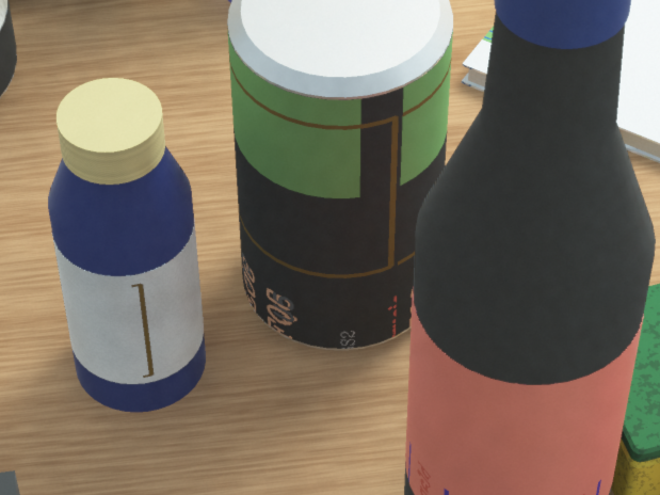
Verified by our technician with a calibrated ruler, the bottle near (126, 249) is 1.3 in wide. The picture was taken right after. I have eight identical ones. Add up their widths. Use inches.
It works out to 10.4 in.
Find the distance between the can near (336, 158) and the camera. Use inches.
Along the camera's viewing axis, the can near (336, 158) is 17.5 in out.
